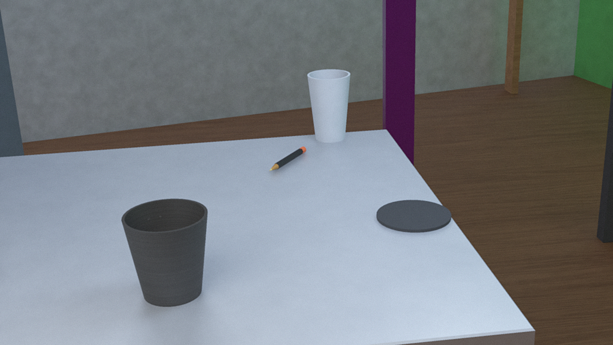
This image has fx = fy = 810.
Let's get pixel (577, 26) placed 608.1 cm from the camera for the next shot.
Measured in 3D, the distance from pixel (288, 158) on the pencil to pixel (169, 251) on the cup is 43.7 cm.
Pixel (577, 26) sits 445 cm from the camera.
